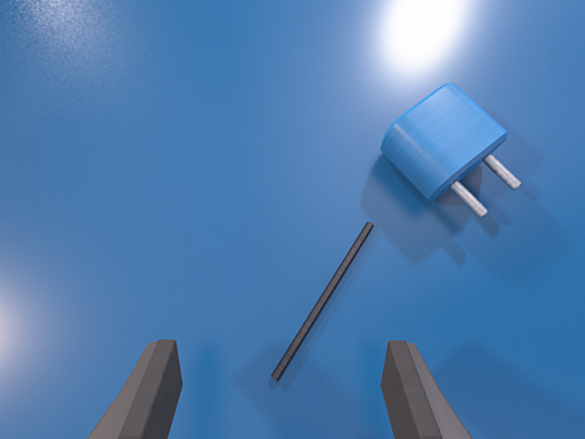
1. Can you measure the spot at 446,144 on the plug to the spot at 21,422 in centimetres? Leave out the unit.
19
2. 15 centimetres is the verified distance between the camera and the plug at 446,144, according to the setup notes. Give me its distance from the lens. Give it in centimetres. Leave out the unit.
15
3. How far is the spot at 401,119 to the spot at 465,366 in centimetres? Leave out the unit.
10
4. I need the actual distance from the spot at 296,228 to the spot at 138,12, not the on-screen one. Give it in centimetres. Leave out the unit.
14.7
